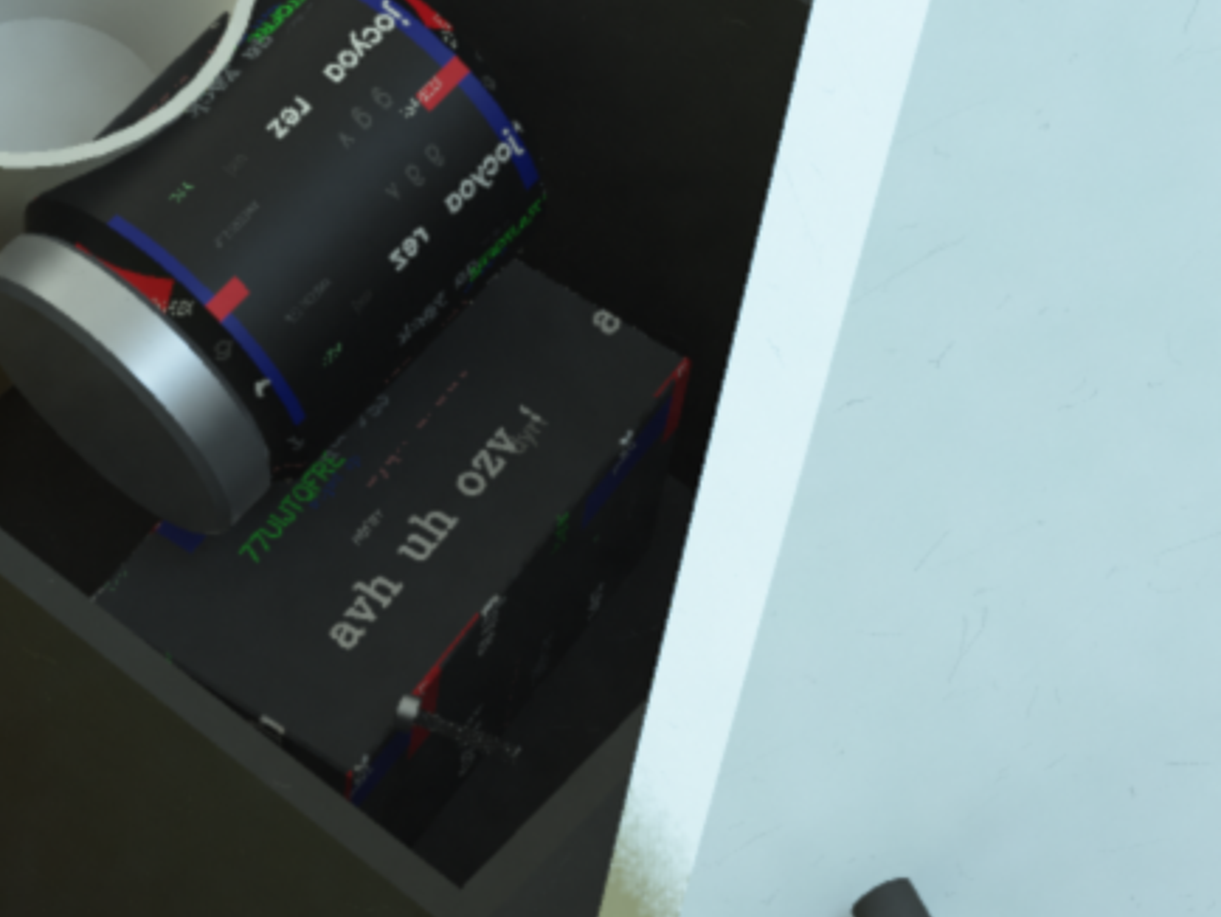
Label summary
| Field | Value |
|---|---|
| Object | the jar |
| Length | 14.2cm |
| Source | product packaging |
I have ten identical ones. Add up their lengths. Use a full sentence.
That would be 142cm.
